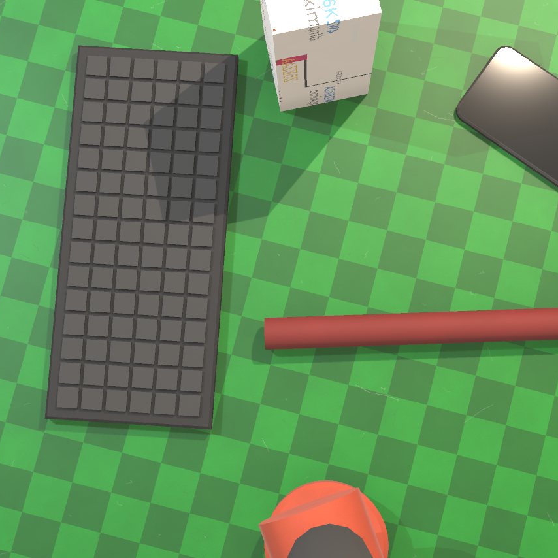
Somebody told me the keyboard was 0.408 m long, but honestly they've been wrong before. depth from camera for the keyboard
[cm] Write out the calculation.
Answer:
Physical span ≈ 30.0 cm
Opposite edges: (128, 424), (155, 49)
Span in the image = sqrt((155 - 128)^2 + (424 - 49)^2) = 376 px
Focal length ≈ 1160 px
Distance from the camera = focal length * physical span / span in the image = 1160 * 30.0 / 376 = 92.6 cm
